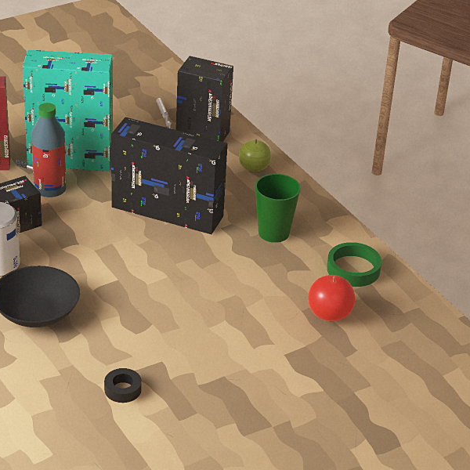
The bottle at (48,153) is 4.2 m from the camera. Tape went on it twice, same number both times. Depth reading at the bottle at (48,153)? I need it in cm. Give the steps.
Distance from the camera = 420.0 cm, as given
No estimate is needed, so the answer is 420.0 cm.
